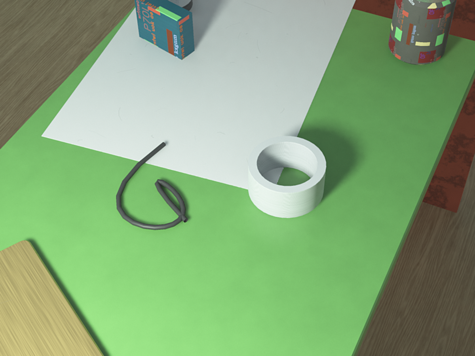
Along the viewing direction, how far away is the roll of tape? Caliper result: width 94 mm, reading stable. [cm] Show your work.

Real size = 9.4 cm (from the question)
Edge pixels: (248, 177), (324, 177)
Size in the image = 324 − 248 = 76 px
Focal length ≈ 800 px
Distance from the camera = focal length × real size ÷ size in the image = 800 × 9.4 ÷ 76 = 98.9 cm
